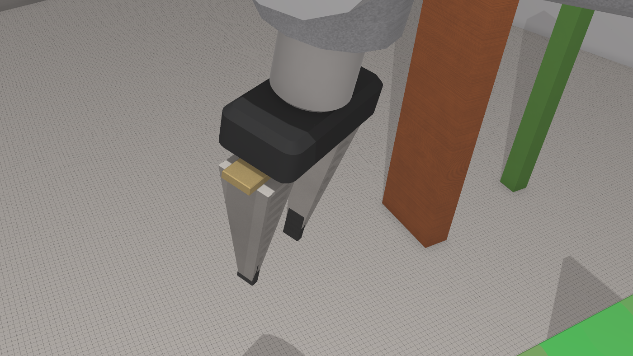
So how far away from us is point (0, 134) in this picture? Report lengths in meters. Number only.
2.295
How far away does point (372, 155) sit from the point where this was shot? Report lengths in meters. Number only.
2.404
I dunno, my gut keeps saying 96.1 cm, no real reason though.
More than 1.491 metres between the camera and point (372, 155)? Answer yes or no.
yes
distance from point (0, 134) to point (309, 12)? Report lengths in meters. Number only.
2.383
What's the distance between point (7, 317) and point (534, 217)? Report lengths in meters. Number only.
1.746
